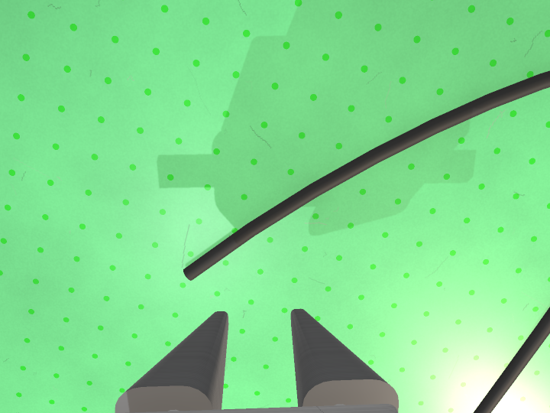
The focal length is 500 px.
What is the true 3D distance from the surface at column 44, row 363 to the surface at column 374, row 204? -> approximately 14.9 centimeters
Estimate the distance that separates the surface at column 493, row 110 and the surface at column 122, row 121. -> approximately 13 centimeters
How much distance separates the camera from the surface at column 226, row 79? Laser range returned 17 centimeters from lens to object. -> 17 centimeters
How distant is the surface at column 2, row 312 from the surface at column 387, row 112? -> approximately 16.5 centimeters
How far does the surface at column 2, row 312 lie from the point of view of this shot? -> approximately 19.8 centimeters
